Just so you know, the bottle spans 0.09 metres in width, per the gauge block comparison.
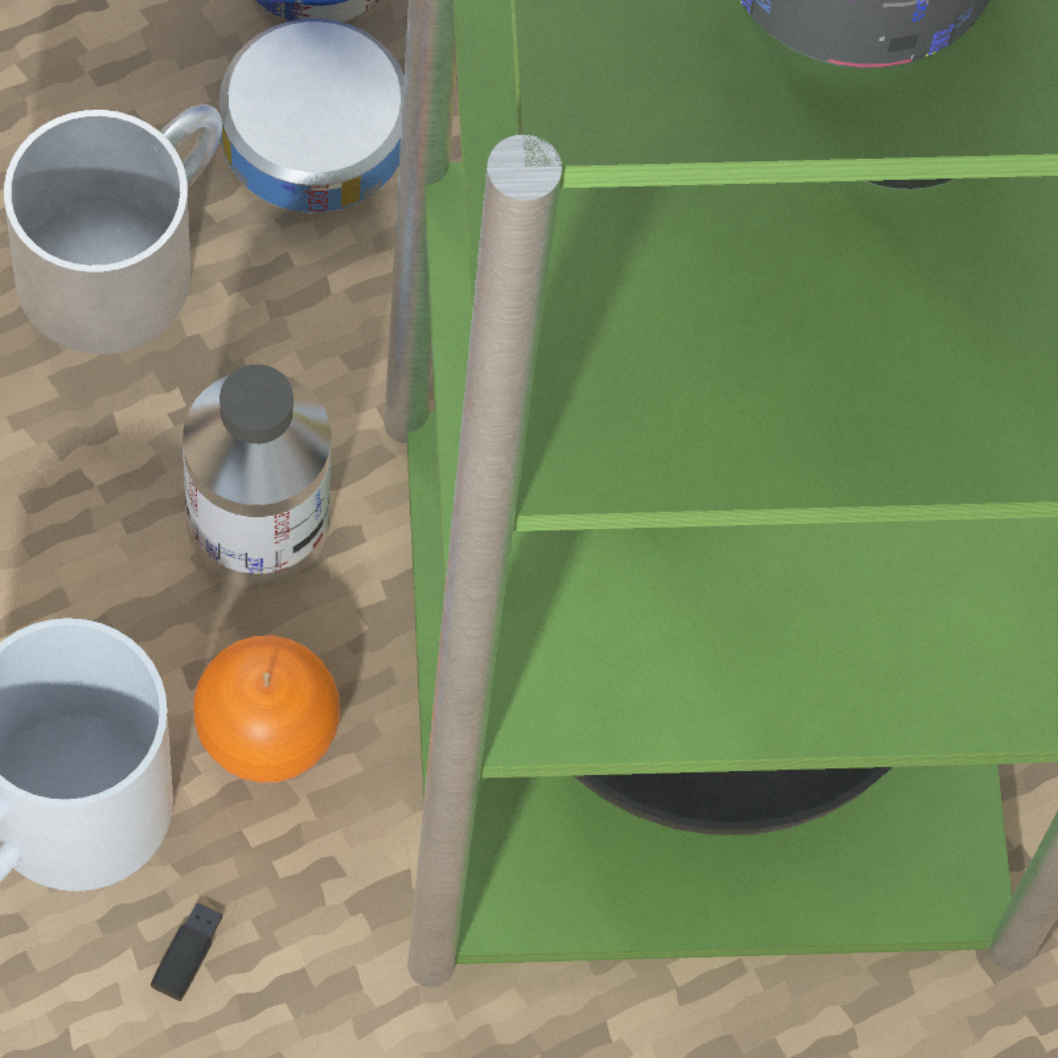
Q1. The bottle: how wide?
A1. 0.09 metres

